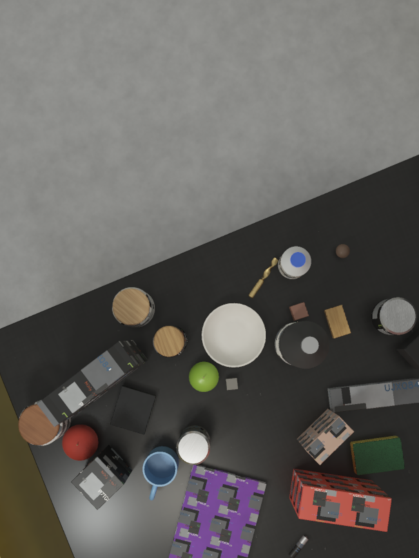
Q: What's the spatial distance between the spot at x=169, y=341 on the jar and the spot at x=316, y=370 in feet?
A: Roughly 1.1 ft.
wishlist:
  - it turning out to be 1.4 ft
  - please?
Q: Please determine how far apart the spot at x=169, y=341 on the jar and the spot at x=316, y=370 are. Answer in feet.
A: The distance is about 1.1 ft.
